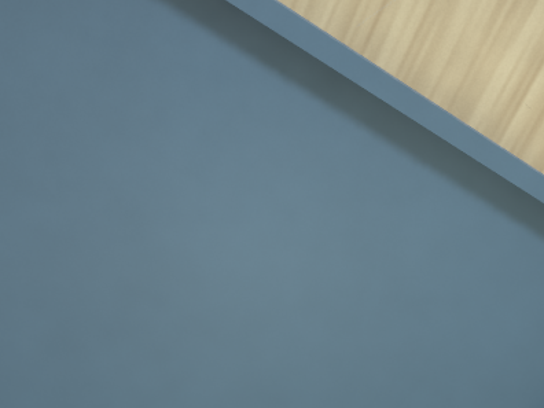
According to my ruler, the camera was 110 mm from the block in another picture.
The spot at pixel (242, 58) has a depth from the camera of 202 mm.
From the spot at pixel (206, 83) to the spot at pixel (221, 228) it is 53 mm.
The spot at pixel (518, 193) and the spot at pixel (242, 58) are 109 mm apart.
